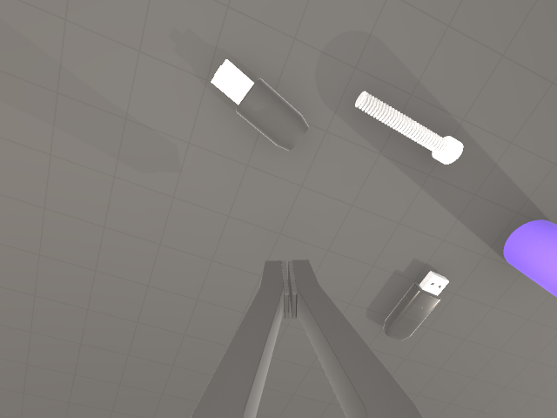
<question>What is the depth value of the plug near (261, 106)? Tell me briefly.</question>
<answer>Looks like 4.9 inches.</answer>
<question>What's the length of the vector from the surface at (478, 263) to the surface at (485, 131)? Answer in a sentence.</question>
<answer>It comes to 3.2 inches.</answer>
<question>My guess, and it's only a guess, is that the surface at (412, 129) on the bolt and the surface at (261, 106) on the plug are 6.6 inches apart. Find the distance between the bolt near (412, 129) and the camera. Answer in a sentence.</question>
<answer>It's about 5.3 inches away.</answer>
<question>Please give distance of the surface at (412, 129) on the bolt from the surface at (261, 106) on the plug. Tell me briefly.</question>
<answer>Close to 2.8 inches.</answer>
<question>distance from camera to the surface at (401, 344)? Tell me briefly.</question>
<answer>Somewhere near 8 inches.</answer>
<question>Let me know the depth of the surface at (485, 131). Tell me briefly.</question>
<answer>5.8 inches from the camera.</answer>
